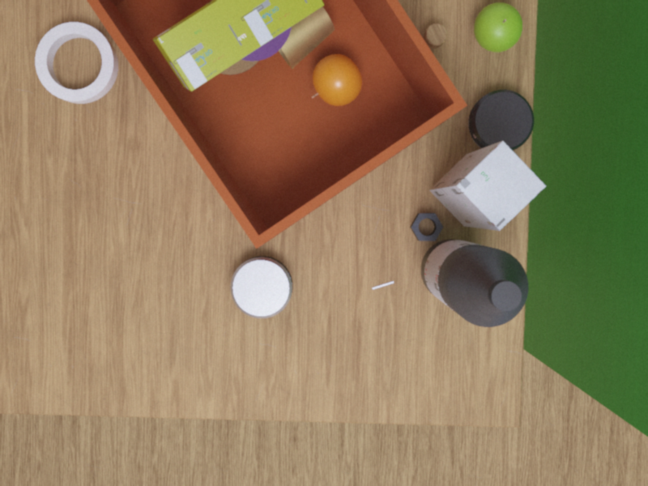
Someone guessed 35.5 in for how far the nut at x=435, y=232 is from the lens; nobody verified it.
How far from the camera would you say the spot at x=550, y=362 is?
The spot at x=550, y=362 sits about 59.4 in away.
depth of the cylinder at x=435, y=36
Somewhere near 39.3 in.
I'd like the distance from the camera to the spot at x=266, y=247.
40.8 in, roughly.
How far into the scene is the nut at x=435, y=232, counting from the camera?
It's roughly 39.9 in from the lens.
